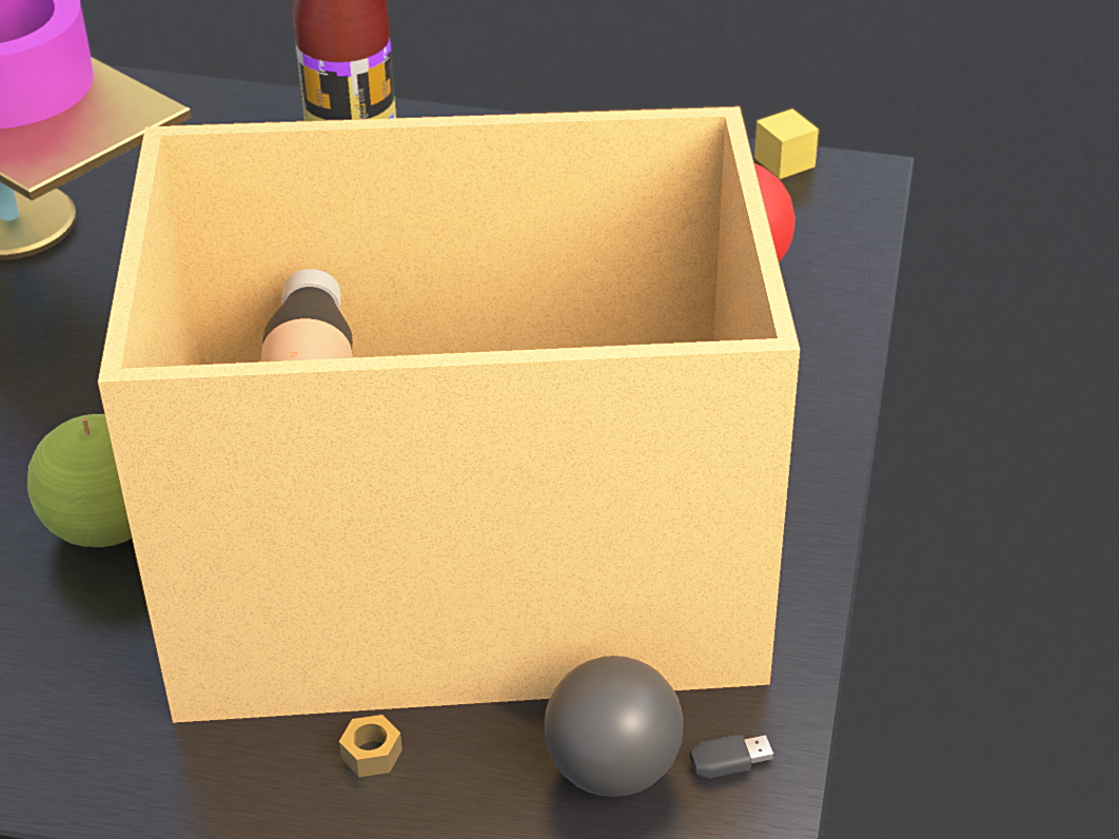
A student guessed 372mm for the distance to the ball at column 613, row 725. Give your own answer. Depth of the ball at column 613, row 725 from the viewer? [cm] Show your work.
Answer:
True size ≈ 6.4 cm
Edges: (545, 726), (682, 726)
Apparent size = 682 − 545 = 137 px
Focal length ≈ 1920 px
Depth = focal length × true size / apparent size = 1920 × 6.4 / 137 = 89.7 cm
